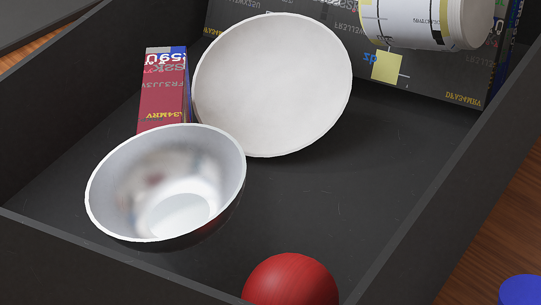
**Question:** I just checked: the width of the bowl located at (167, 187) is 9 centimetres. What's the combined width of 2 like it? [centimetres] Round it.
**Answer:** 18

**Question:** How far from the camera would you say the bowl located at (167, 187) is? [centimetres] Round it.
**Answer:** 65

